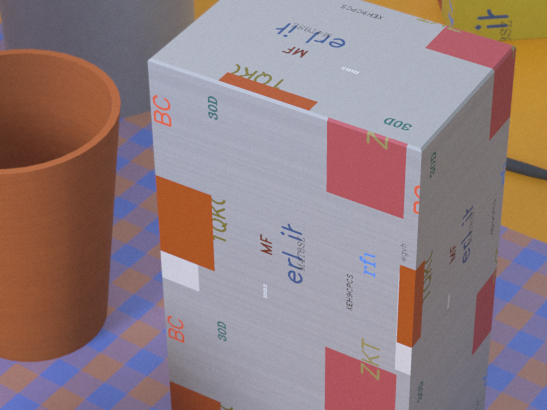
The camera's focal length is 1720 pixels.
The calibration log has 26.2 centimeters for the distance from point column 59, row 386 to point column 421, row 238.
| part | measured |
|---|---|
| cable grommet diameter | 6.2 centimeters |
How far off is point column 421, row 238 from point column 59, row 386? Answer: No need to estimate: it's 26.2 centimeters.
